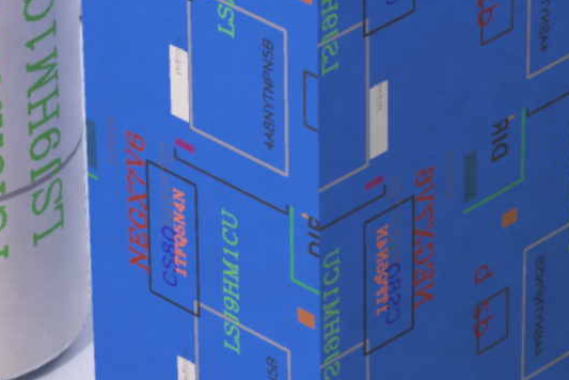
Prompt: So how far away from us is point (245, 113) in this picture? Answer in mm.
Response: roughly 898mm

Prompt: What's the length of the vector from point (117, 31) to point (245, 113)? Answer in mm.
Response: roughly 34mm

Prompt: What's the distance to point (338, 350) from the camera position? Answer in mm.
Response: roughly 913mm

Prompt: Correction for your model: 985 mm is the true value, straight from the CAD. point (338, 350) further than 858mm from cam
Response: yes

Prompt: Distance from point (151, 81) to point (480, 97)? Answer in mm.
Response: roughly 68mm

